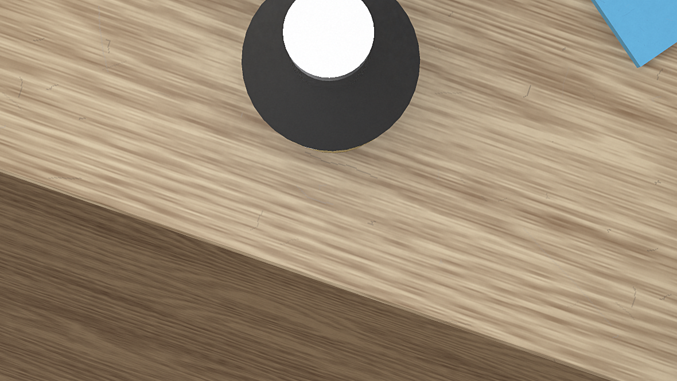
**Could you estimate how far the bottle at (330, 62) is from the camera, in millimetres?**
395 mm

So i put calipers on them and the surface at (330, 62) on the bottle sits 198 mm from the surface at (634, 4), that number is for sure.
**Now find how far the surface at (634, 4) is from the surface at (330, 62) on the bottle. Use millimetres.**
198 mm

